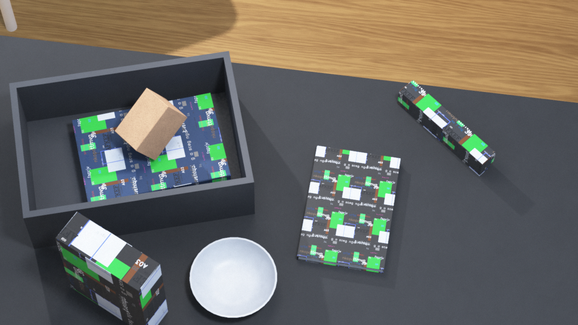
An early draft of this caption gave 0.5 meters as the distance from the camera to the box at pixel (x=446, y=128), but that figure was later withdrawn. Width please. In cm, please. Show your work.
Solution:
Distance ≈ 247.4 cm
Edges: (436, 138), (455, 117)
Size in the image = √((455 - 436)² + (138 - 117)²) = 28 px
Focal length ≈ 1410 px
Physical size = distance · size in the image / focal length = 247.4 · 28 / 1410 = 4.9 cm
